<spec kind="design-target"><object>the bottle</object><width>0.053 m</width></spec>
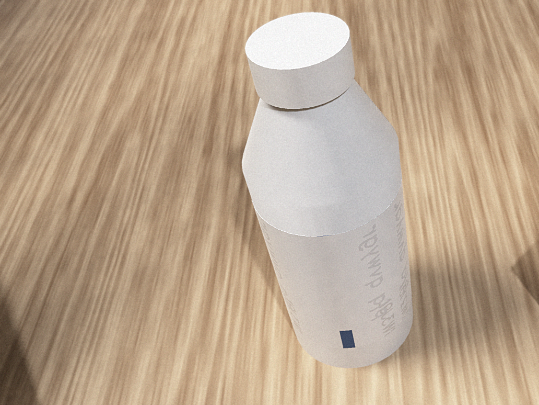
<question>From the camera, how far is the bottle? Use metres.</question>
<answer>0.19</answer>
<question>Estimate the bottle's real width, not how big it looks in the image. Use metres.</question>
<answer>0.049</answer>
